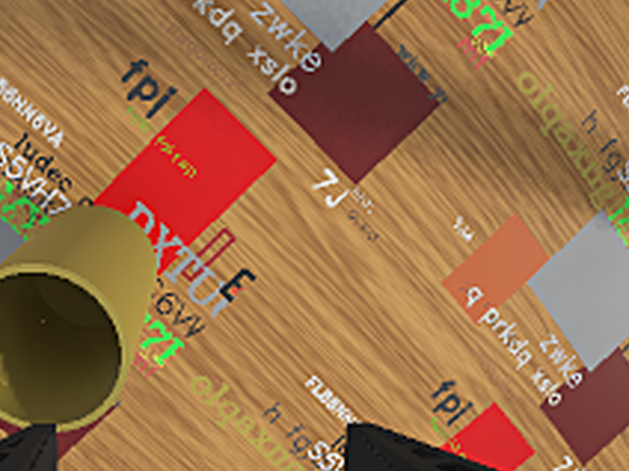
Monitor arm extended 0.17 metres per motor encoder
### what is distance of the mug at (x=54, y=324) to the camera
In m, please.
Approximately 0.32 metres.

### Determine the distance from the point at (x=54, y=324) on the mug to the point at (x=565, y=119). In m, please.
That's roughly 0.286 metres.

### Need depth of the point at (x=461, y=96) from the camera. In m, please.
I'd estimate 0.337 metres.

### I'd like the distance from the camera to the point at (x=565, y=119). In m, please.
The point at (x=565, y=119) sits about 0.347 metres away.

